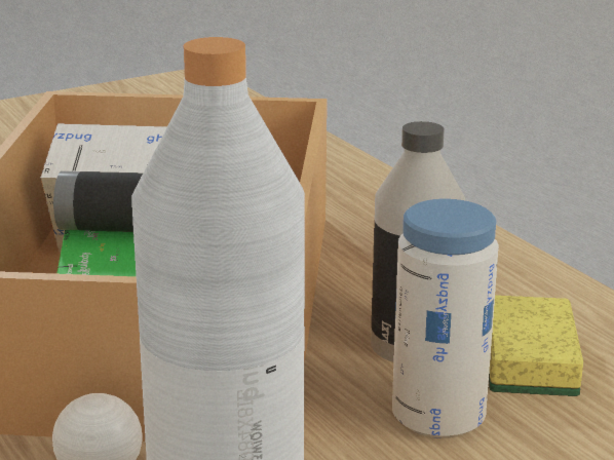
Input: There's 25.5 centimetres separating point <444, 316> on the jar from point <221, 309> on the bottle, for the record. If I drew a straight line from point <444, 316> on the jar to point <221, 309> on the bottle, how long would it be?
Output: 25.5 centimetres
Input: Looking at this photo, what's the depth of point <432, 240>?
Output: approximately 86.4 centimetres
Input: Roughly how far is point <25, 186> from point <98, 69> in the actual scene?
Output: approximately 363.7 centimetres
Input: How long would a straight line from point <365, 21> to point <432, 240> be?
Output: approximately 460.8 centimetres
